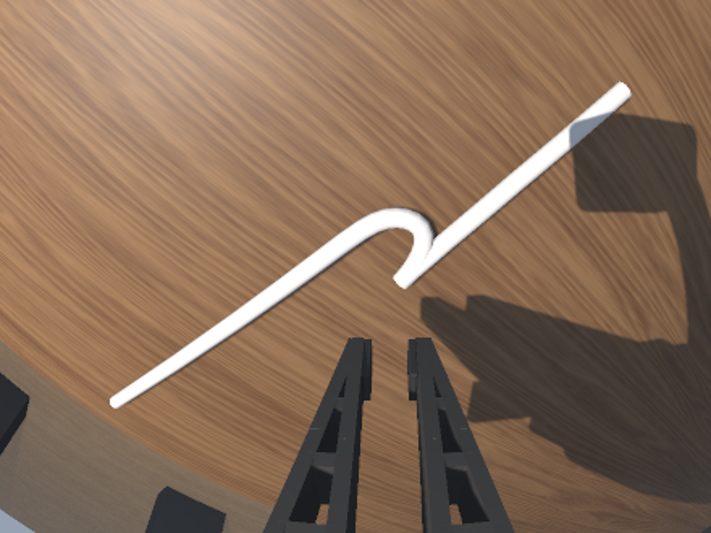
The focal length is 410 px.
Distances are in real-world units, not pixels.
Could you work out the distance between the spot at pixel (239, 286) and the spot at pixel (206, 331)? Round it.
0.03 meters
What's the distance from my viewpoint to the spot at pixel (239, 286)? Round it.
0.15 meters
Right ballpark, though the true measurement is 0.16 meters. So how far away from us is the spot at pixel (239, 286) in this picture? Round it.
0.16 meters
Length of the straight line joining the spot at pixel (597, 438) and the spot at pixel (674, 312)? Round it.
0.1 meters
